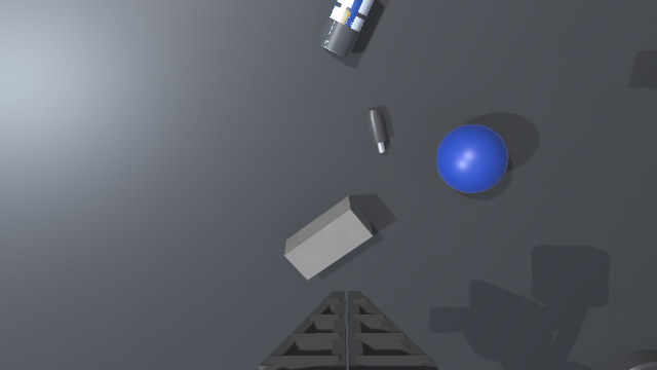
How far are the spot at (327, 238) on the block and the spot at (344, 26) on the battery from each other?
~17.6 centimeters.

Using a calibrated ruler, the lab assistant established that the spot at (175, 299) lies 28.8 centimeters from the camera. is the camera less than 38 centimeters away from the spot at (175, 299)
Yep.

